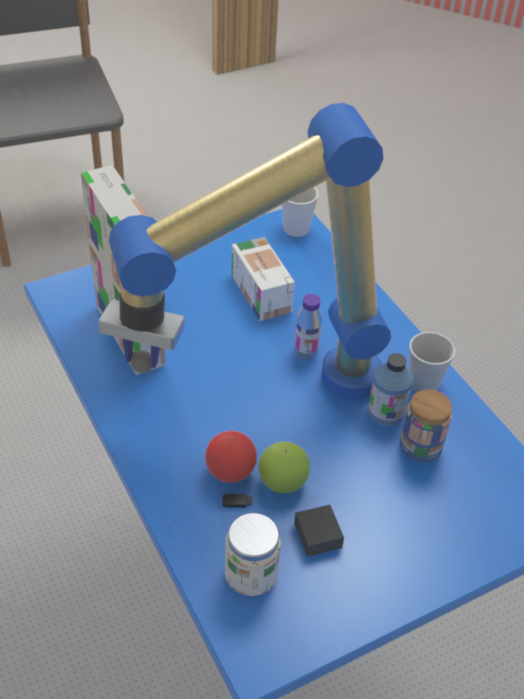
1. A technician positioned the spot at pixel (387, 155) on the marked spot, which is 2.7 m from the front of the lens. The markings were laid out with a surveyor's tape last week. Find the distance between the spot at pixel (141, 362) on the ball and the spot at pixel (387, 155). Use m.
1.76
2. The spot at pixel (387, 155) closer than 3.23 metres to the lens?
Yes
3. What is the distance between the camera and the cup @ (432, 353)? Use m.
1.26
